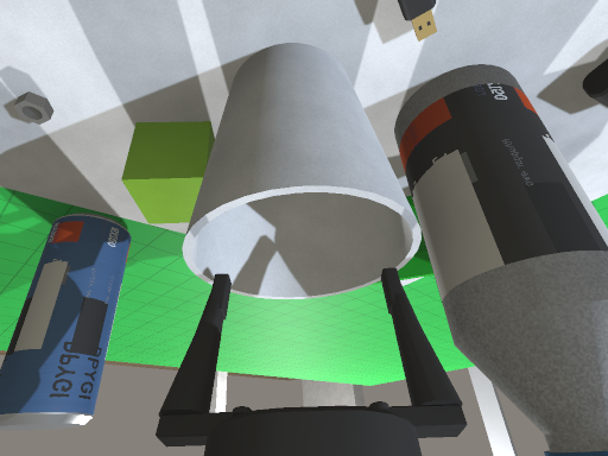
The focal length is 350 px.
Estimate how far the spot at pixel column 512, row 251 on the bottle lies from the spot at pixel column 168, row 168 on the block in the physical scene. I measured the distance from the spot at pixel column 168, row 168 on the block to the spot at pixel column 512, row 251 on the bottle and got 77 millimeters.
77 millimeters, as you mentioned.

